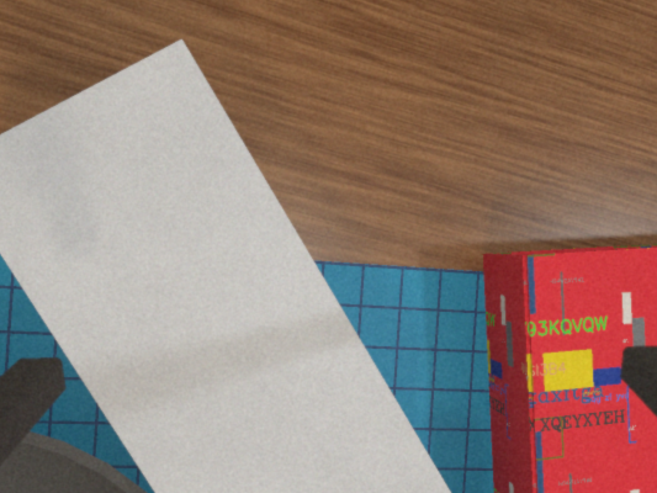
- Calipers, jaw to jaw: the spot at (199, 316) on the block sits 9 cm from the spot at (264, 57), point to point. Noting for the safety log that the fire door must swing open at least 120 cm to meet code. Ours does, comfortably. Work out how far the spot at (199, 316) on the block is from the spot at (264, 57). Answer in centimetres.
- 9 cm.
